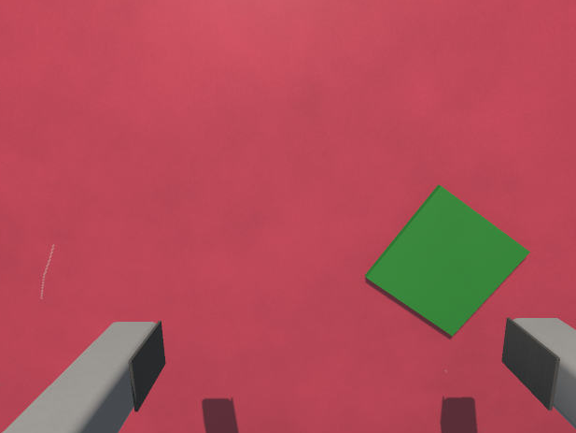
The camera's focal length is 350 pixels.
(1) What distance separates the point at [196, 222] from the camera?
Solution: Around 0.149 meters.
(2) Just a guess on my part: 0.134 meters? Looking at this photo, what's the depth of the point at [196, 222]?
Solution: 0.149 meters or so.
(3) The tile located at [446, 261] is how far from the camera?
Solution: Around 0.149 meters.
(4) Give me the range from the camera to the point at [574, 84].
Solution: Approximately 0.134 meters.
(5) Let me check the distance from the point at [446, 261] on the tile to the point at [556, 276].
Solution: Roughly 0.05 meters.
